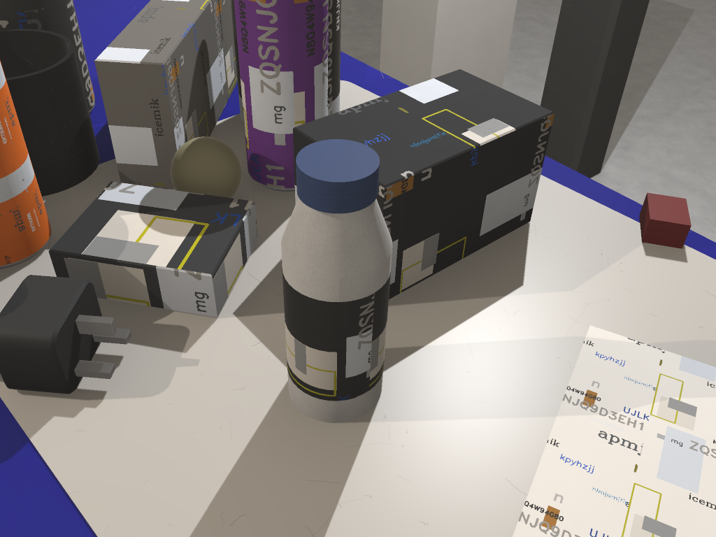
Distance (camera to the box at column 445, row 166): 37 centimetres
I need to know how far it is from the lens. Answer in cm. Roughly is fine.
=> 37 centimetres
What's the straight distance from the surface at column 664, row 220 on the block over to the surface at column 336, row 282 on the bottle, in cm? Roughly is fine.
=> 26 centimetres
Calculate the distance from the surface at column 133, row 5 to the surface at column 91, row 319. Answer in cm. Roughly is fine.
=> 54 centimetres
